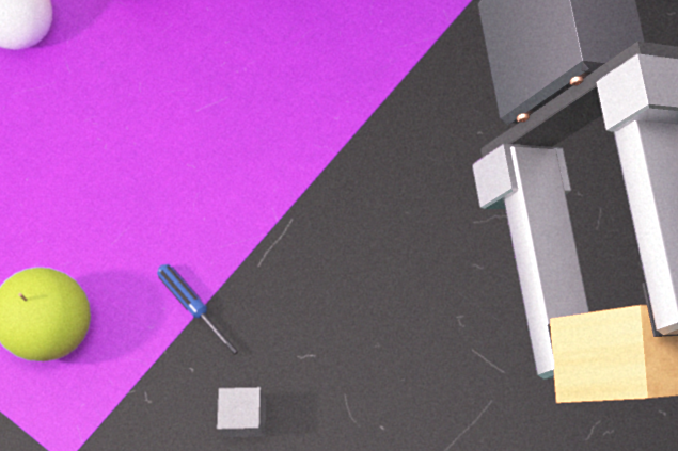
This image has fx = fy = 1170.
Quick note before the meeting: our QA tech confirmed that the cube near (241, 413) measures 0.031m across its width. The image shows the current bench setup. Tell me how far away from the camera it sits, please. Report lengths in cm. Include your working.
Physical size = 3.1 cm (your figure)
Edge pixels: (218, 412), (265, 412)
Size in pixels = 265 - 218 = 47 px
Depth = focal length * physical size / size in pixels = 1170 * 3.1 / 47 = 77.2 cm
